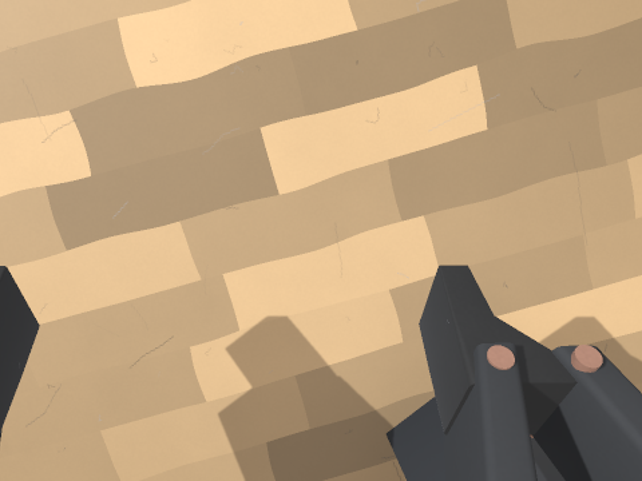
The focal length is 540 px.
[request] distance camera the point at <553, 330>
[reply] approx. 0.183 m
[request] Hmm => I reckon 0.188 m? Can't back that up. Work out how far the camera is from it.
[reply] approx. 0.183 m
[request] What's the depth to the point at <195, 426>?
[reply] approx. 0.174 m
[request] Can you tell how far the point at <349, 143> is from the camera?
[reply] approx. 0.163 m
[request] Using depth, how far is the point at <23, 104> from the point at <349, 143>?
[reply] approx. 0.094 m
